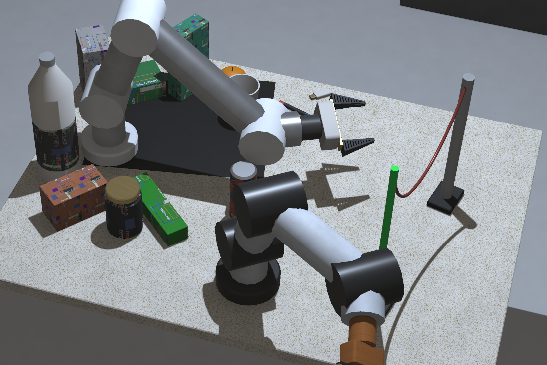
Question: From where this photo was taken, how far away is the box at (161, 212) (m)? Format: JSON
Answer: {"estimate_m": 2.56}

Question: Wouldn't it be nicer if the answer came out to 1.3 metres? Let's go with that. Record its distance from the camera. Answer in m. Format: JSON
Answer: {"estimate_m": 2.56}

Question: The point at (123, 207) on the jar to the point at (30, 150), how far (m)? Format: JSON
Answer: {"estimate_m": 1.23}

